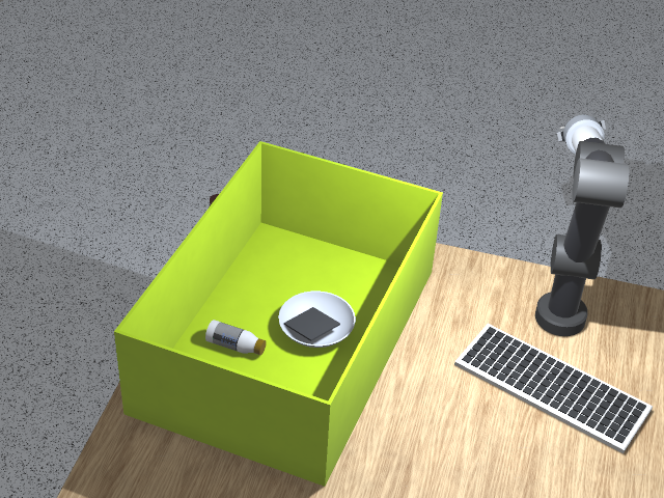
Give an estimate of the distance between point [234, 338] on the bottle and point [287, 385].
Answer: 0.14 m
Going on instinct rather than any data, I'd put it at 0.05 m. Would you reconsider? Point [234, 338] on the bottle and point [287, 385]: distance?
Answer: 0.14 m
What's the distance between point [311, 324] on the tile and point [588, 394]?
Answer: 0.55 m
